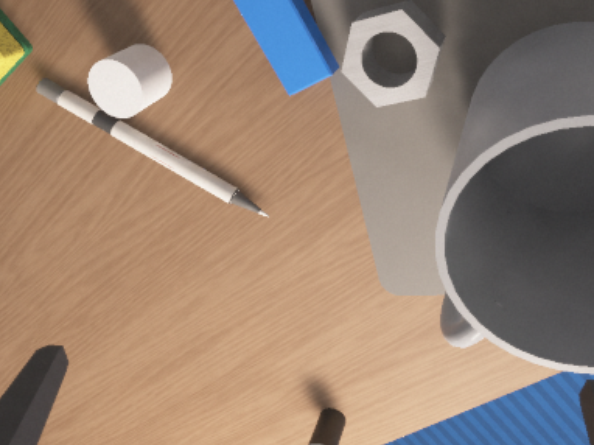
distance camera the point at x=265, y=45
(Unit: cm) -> About 28.3 centimeters.
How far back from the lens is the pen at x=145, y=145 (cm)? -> About 34.3 centimeters.
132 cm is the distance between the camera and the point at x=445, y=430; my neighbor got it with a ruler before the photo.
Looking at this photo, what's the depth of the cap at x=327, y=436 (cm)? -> About 39.4 centimeters.
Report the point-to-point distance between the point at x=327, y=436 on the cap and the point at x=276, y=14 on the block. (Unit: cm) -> About 25.6 centimeters.
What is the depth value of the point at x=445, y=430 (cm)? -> 132 centimeters.
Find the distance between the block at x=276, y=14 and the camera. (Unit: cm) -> About 27.3 centimeters.
